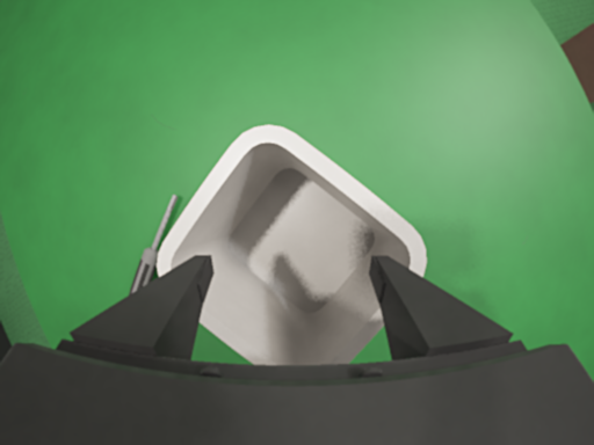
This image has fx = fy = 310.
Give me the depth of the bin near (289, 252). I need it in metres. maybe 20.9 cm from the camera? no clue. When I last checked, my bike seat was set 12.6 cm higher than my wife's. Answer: 0.204 m
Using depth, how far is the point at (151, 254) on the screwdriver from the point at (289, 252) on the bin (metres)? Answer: 0.099 m
